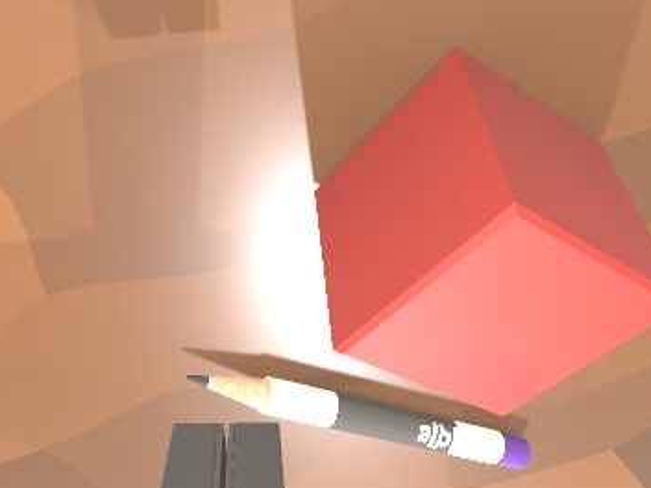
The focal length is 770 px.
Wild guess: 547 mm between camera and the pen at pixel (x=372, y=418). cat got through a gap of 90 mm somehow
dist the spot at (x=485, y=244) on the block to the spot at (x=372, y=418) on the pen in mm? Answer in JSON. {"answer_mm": 101}
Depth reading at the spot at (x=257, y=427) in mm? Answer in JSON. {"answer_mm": 116}
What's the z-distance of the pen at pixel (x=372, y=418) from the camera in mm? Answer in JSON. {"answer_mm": 192}
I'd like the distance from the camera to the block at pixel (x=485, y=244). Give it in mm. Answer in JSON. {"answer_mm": 101}
